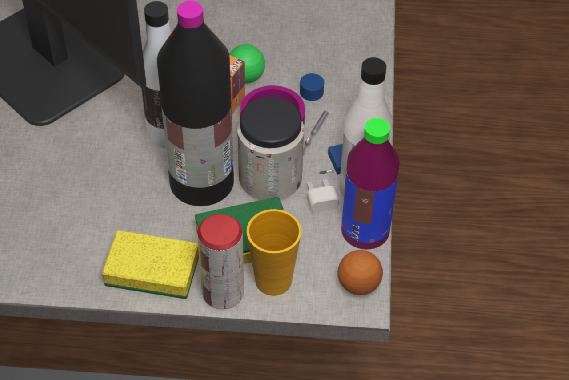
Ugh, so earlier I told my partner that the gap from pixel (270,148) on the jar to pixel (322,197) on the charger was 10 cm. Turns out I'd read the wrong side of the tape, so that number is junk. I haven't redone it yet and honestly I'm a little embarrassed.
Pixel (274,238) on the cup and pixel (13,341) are 89 cm apart.
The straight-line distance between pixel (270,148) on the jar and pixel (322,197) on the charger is 11 cm.
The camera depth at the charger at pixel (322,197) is 148 cm.
